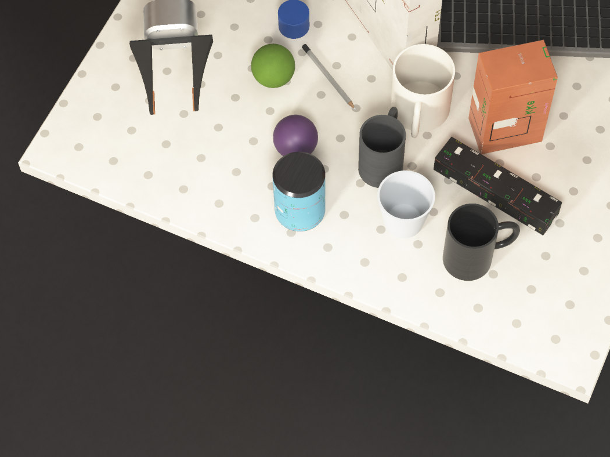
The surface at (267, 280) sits 3.2 m from the camera.
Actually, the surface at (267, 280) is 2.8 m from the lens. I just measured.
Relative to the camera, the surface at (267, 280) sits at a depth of 2.8 m.
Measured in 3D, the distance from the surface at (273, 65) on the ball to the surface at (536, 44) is 0.3 m.
